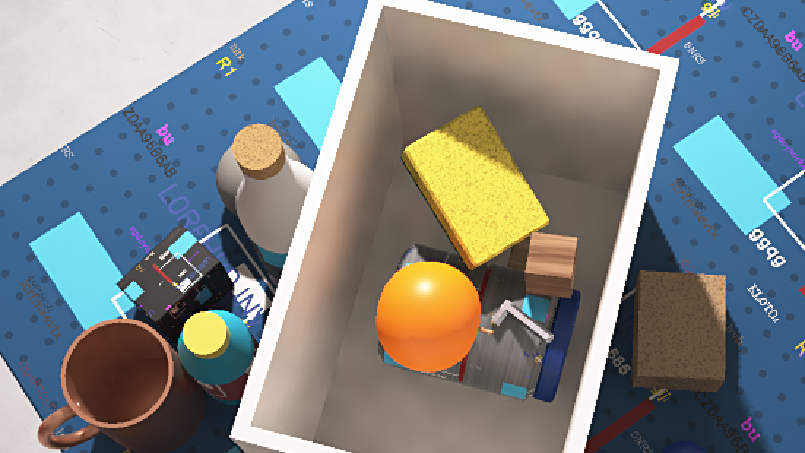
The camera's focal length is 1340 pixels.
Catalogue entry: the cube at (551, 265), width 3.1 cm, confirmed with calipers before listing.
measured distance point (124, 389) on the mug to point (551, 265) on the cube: 34.9 cm
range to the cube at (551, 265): 88.8 cm
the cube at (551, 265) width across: 3.1 cm
